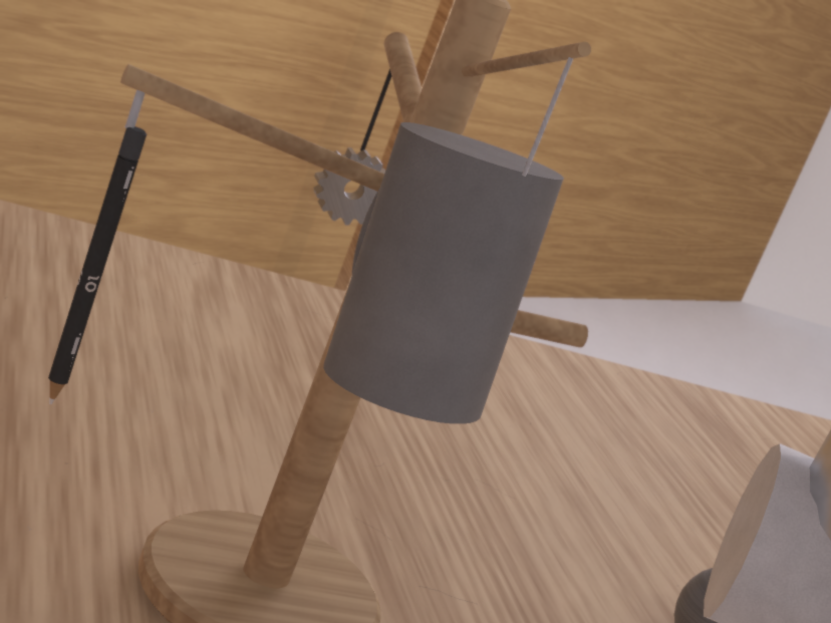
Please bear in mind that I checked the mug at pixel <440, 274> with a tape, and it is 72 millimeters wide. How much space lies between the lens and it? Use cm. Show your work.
Real size: about 7.2 cm (given)
Endpoints: (355, 247), (519, 304)
Size in pixels = sqrt((519 - 355)^2 + (304 - 247)^2) = 174 px
Focal length: about 1440 px
Depth = focal length * real size / size in pixels = 1440 * 7.2 / 174 = 59.6 cm
